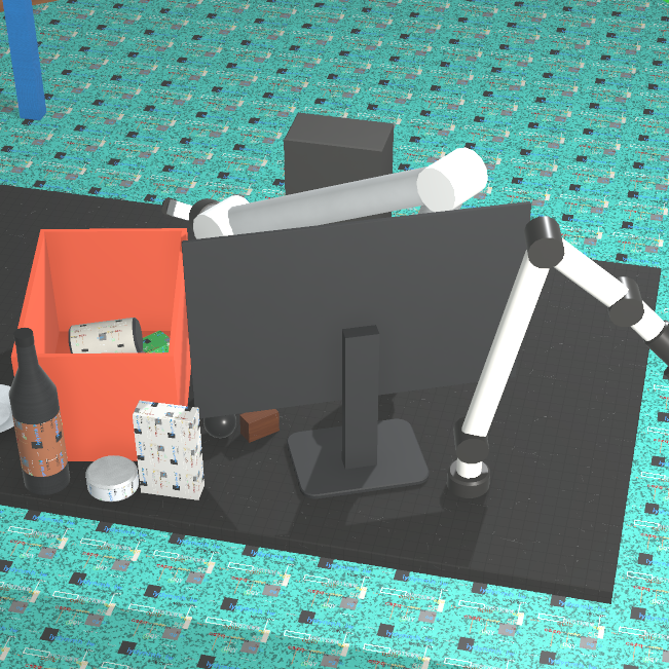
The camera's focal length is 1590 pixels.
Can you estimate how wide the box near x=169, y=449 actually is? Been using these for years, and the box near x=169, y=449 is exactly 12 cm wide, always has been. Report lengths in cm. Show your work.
Actual size ~ 12.0 cm (from the question)
Answer: 12.0 cm
